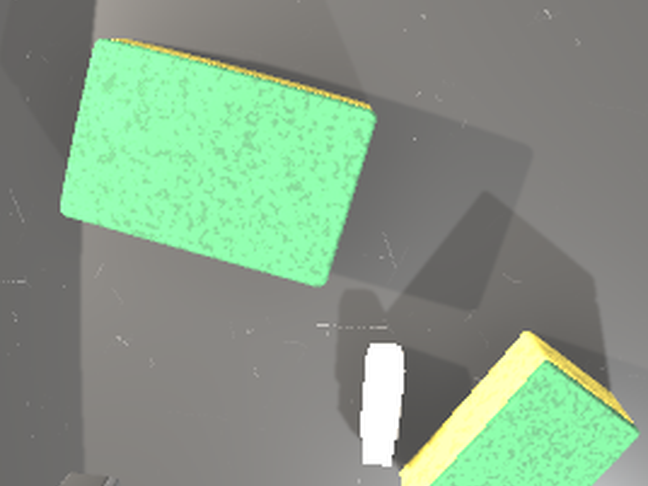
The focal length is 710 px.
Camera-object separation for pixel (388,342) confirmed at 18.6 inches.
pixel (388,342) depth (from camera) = 18.6 inches
